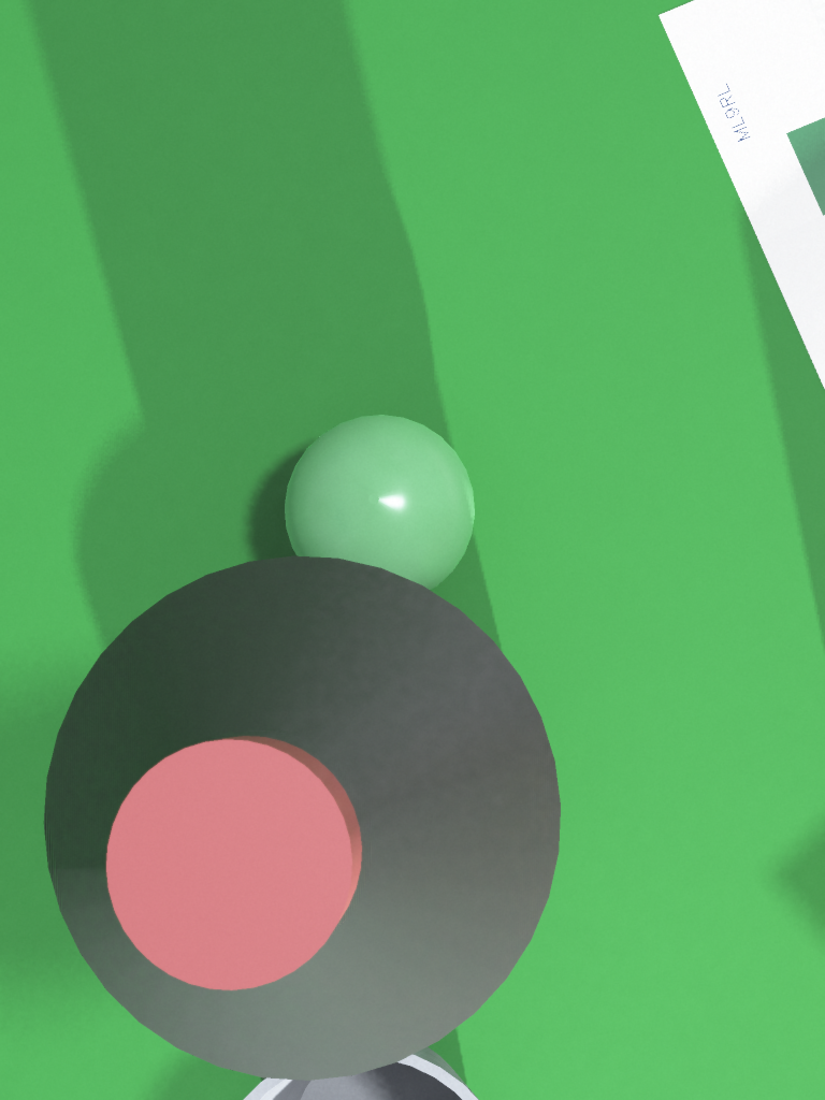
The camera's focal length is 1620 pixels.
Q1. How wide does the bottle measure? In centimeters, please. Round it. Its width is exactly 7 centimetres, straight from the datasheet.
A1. 7 centimetres

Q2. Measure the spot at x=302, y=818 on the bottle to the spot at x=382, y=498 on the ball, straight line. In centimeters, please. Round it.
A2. about 21 centimetres

